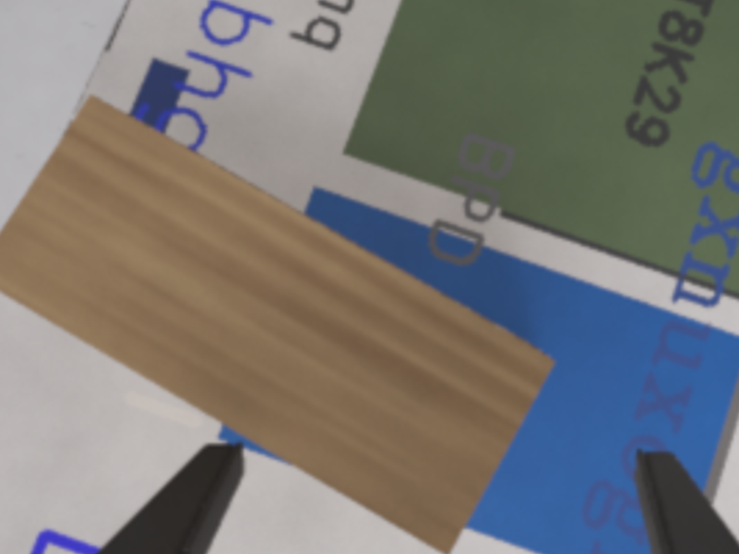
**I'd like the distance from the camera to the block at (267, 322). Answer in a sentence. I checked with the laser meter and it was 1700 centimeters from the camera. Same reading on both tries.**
Roughly 16.5 centimeters. The 1700 centimeters figure must have the wrong number or unit.

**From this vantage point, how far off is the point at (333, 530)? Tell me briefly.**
Somewhere near 22.3 centimeters.

